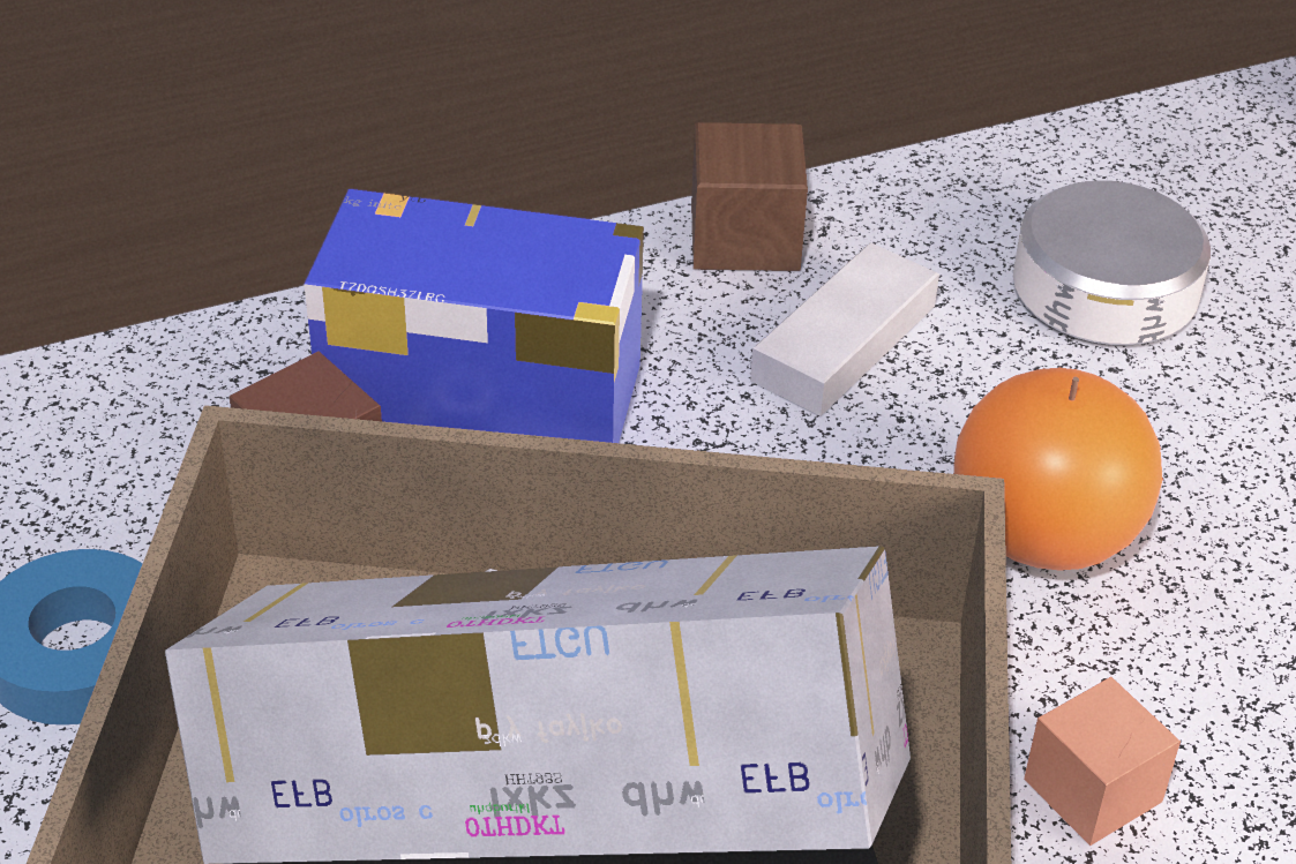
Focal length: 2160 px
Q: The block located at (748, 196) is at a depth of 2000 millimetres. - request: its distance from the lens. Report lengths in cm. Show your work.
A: Distance ≈ 200.0 cm (as stated)
So the depth is 200.0 cm.
